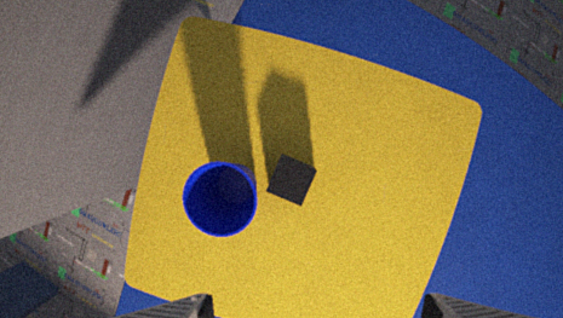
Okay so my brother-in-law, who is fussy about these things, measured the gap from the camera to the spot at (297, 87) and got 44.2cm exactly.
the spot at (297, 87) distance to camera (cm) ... 44.2
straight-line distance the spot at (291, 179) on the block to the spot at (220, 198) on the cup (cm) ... 10.5
